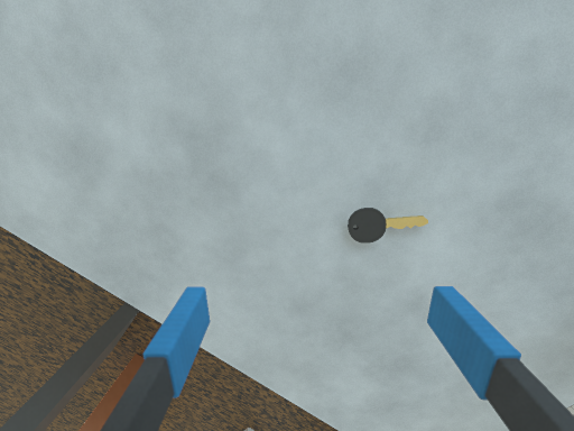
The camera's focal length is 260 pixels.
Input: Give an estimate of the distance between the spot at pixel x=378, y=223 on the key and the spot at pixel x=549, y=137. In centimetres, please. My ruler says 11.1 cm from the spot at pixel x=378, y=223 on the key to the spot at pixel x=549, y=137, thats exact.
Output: 11.1 cm
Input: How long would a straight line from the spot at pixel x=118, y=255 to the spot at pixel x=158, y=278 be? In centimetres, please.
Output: approx. 3.7 cm
